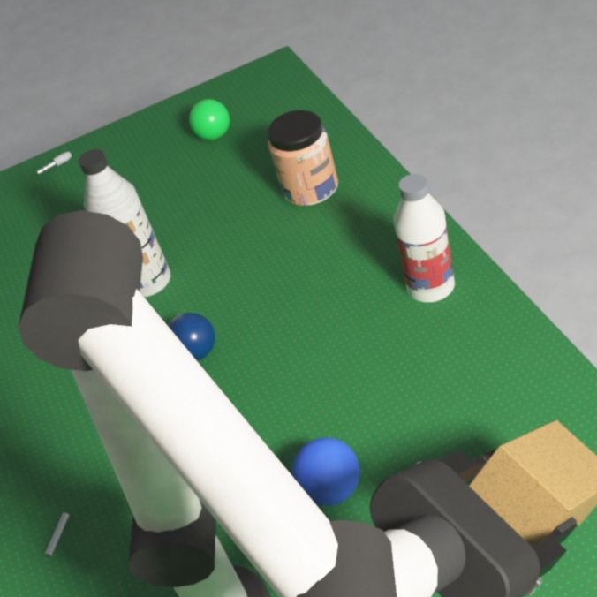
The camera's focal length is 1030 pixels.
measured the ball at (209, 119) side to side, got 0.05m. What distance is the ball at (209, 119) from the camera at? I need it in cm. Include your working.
Actual size ~ 5.0 cm (from the question)
Opposite edges: (189, 120), (229, 120)
Apparent size = 229 - 189 = 40 px
Distance from the camera = focal length * actual size / apparent size = 1030 * 5.0 / 40 = 128.8 cm
